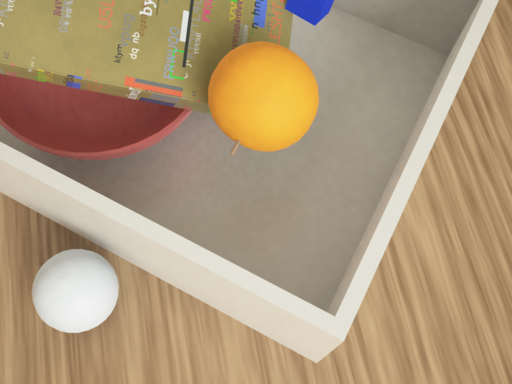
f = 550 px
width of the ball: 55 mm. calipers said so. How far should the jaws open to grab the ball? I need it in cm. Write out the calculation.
True size = 5.5 cm (as stated)
No estimate is needed, so the answer is 5.5 cm.
